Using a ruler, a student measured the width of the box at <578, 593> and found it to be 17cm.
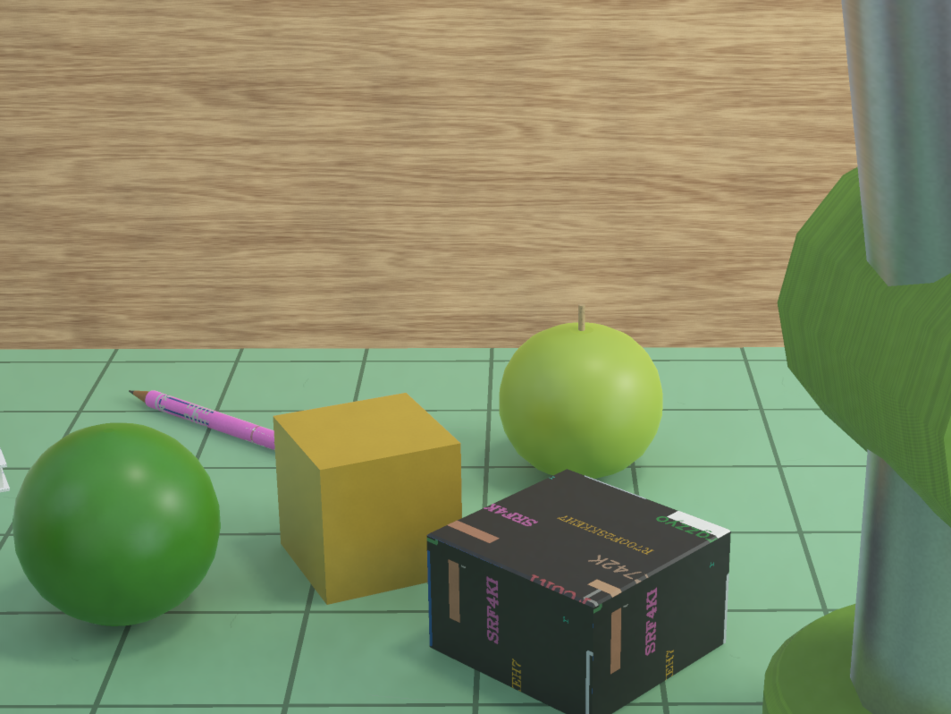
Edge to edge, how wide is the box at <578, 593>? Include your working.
Physical span = 17.0 cm (as stated)
Answer: 17.0 cm
